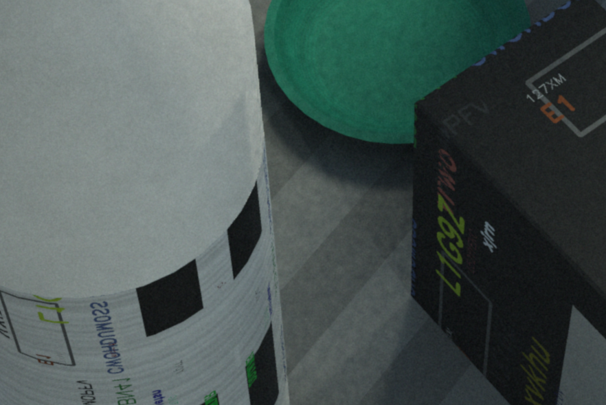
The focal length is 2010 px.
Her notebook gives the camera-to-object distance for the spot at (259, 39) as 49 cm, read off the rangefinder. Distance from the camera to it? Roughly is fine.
49 cm.

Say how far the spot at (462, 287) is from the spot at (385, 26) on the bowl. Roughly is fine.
About 9 cm.

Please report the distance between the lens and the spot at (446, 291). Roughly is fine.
About 43 cm.

